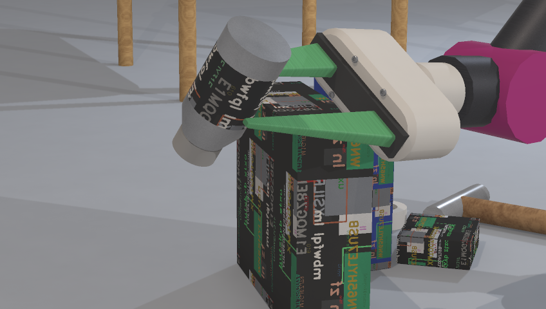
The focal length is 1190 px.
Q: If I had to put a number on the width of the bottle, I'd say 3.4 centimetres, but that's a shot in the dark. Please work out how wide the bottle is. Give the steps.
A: Depth ≈ 72.0 cm
Edges: (197, 75), (256, 111)
Apparent span = √((256 - 197)² + (111 - 75)²) = 69 px
Real span = depth · apparent span / focal length = 72.0 · 69 / 1190 = 4.2 cm
